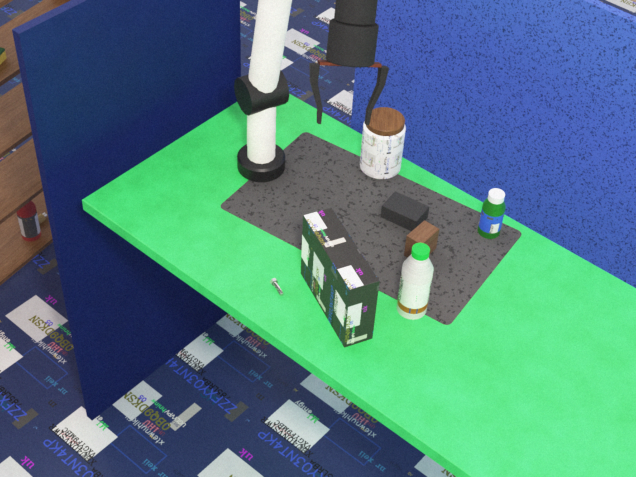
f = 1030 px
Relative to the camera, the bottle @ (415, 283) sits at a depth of 1.8 meters.
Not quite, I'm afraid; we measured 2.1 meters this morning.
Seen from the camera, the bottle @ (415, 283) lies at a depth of 2.1 meters.
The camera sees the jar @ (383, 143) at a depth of 2.4 meters.
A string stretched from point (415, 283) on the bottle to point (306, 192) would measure 0.5 meters.
